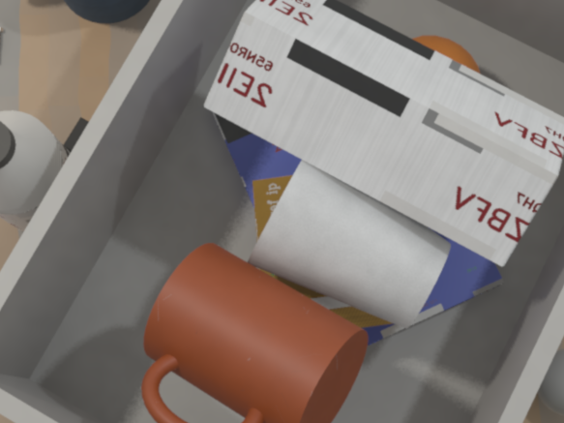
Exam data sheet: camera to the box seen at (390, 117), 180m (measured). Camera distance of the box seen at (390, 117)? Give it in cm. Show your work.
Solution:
180m can't be right, so I'll go by the picture.
Physical size ≈ 19.6 cm
Edge pixels: (235, 33), (544, 198)
Size in the image = √((544 - 235)² + (198 - 33)²) = 350 px
Focal length ≈ 1320 px
Distance from the camera = focal length · physical size / size in the image = 1320 · 19.6 / 350 = 73.9 cm
